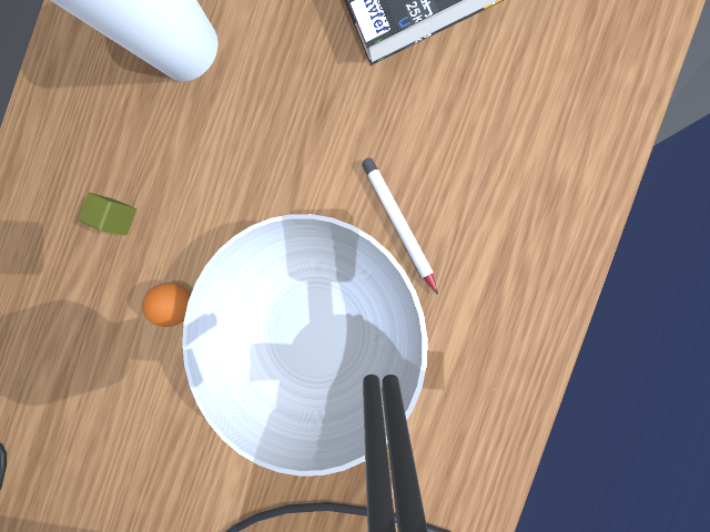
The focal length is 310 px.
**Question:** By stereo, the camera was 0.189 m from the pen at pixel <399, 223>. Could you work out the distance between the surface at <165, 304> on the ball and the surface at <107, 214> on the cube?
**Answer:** 0.083 m

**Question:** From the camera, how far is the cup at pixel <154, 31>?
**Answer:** 0.186 m

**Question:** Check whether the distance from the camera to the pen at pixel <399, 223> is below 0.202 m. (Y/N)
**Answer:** Y

